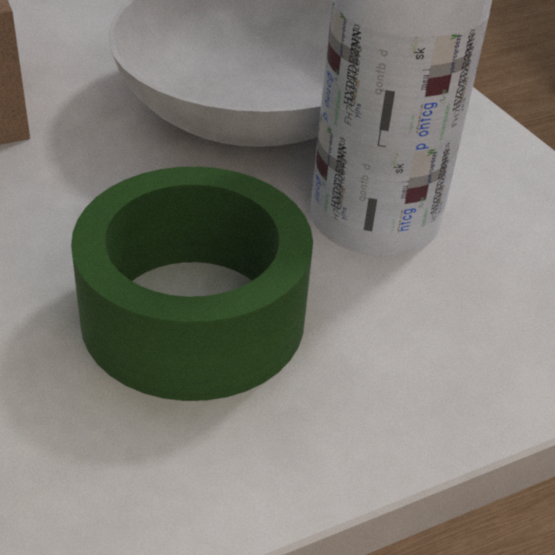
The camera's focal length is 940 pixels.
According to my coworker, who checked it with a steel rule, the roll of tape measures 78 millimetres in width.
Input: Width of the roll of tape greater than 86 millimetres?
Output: no
